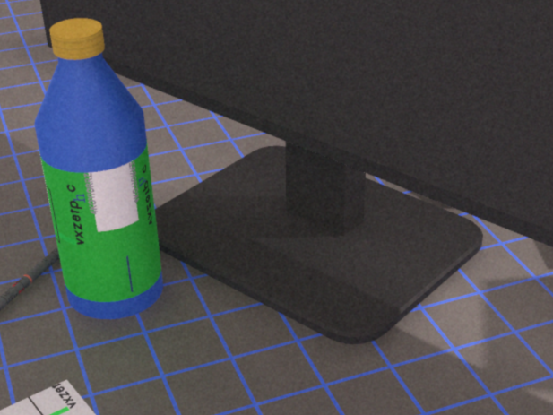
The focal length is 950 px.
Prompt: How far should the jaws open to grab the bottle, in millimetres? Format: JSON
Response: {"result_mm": 64}

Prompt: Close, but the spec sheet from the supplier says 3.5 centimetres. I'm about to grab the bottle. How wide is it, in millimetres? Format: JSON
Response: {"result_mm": 35}

